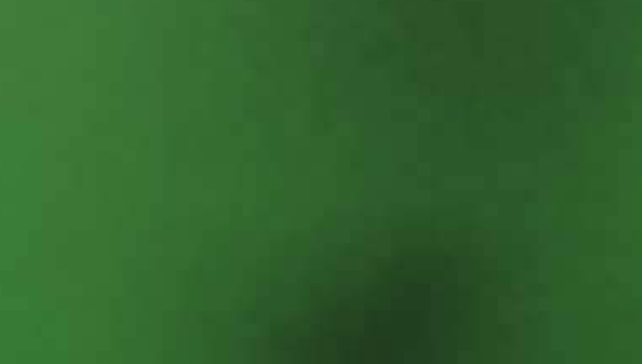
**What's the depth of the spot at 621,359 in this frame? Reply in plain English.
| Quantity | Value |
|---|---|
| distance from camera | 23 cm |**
That's 23 cm.

